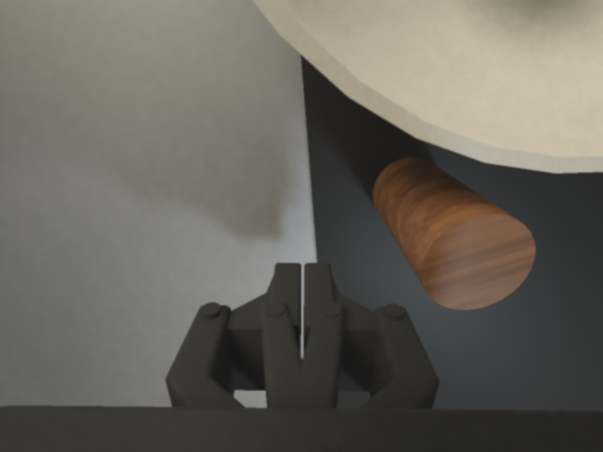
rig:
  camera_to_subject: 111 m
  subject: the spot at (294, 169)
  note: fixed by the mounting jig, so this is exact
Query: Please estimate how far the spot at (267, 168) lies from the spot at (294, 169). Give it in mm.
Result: 9 mm
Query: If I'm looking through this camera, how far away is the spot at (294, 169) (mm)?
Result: About 111 mm, going by the photo. Is 111 m a typo?
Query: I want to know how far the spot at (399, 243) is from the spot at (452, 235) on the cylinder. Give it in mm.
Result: 20 mm
